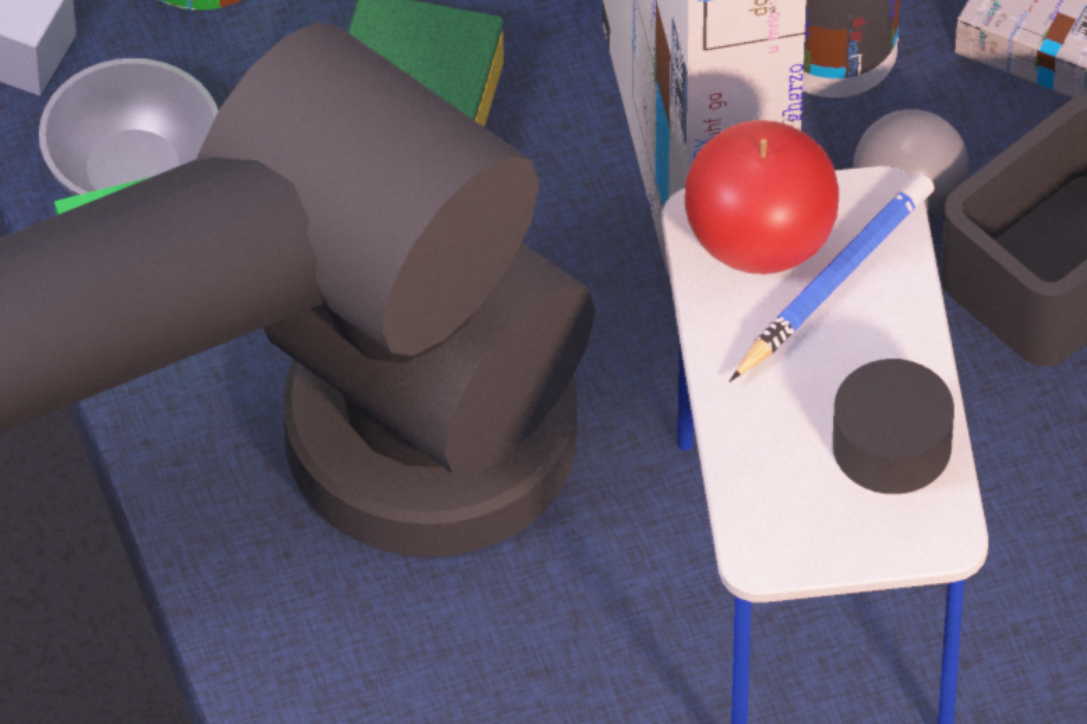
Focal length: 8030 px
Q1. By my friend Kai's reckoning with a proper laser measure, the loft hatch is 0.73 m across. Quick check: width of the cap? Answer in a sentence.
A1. Edge to edge, the cap spans 0.05 m.

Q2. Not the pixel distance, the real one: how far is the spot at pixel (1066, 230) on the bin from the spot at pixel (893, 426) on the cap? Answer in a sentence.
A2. The segment joining the spot at pixel (1066, 230) on the bin and the spot at pixel (893, 426) on the cap has a length of 0.33 m.

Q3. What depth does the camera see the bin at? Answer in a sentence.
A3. The depth of the bin is 3.73 m.

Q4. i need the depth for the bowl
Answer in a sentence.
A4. Seen from the camera, the bowl lies at a depth of 3.77 m.

